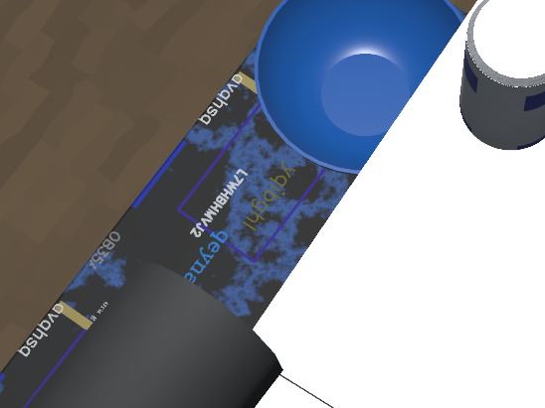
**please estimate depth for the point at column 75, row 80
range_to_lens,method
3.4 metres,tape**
3.4 metres.

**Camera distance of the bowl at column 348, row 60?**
Around 2.45 metres.

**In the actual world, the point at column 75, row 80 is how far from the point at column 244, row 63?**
Around 0.96 metres.

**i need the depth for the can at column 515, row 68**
Around 1.81 metres.

